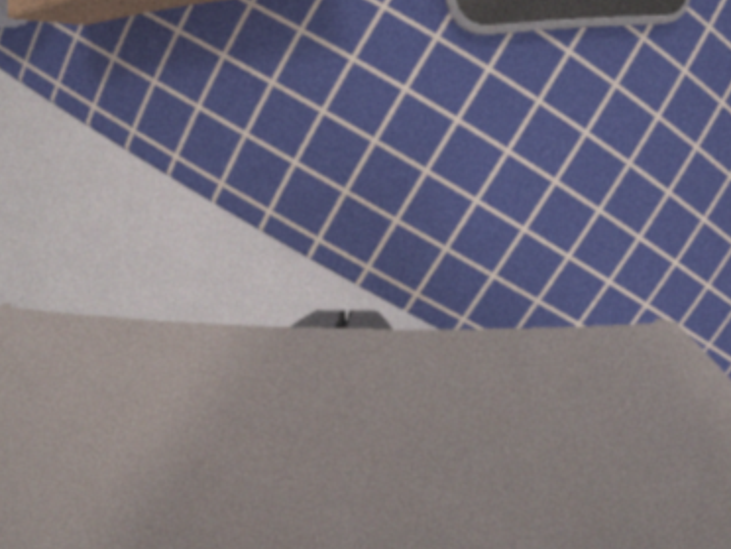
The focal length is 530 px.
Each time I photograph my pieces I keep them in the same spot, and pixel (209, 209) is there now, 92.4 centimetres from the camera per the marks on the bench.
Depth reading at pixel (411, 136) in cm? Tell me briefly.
Depth: 16.7 cm.
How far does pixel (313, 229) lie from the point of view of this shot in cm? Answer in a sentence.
The camera is 18.1 cm from pixel (313, 229).
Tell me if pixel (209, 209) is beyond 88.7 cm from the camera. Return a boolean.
True
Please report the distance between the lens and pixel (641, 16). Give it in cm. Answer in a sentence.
The camera is 13.7 cm from pixel (641, 16).
